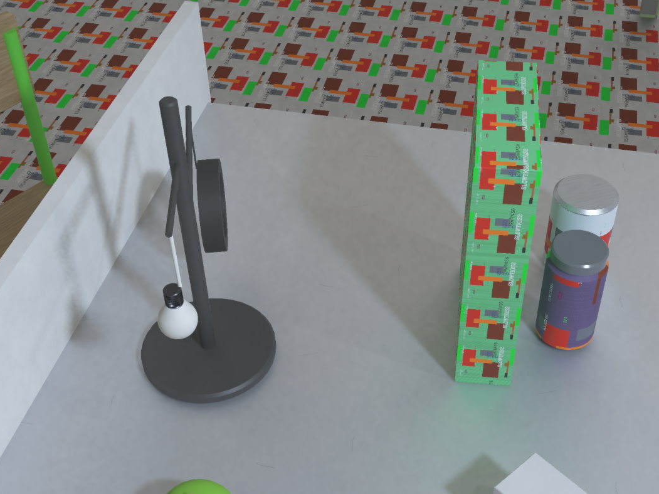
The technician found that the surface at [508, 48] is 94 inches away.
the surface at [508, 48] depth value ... 94 inches.
